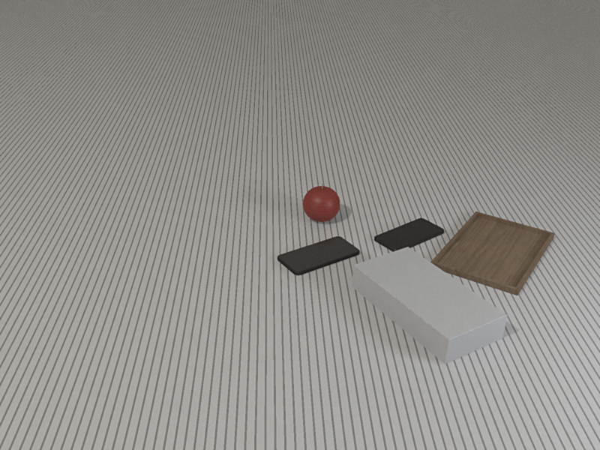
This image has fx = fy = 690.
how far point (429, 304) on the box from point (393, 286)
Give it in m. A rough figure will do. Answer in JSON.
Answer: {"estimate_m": 0.07}
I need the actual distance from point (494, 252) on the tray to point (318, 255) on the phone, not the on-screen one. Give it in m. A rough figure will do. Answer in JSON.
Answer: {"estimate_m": 0.34}
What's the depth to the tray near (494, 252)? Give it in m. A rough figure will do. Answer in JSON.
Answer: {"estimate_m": 1.33}
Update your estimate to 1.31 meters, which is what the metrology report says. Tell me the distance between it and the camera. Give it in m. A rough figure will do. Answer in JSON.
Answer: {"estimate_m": 1.31}
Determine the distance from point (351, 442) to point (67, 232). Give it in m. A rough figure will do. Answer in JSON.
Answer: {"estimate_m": 0.74}
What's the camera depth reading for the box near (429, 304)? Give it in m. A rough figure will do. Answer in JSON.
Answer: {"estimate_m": 1.08}
